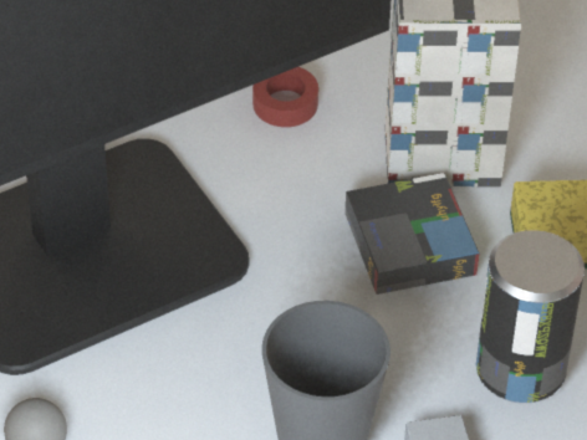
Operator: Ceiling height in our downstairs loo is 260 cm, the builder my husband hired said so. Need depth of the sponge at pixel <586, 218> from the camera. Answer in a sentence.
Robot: That's 165 cm.
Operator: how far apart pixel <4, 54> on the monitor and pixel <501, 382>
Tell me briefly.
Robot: 43 cm
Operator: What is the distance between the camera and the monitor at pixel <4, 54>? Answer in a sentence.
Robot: It's roughly 147 cm from the lens.
